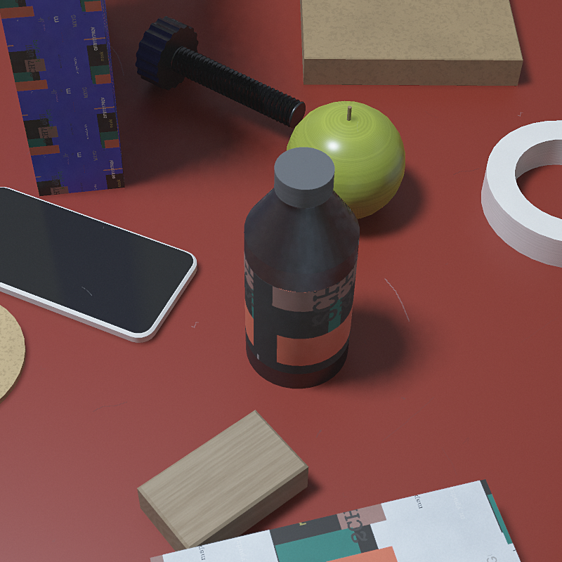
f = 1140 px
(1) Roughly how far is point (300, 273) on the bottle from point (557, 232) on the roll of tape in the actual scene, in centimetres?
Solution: About 21 centimetres
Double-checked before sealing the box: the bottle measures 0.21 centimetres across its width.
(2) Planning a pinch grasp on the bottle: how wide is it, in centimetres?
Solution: 0.21 centimetres can't be right. It looks like about 6 centimetres.
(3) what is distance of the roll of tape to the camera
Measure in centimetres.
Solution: About 71 centimetres
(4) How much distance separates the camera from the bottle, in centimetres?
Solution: About 58 centimetres
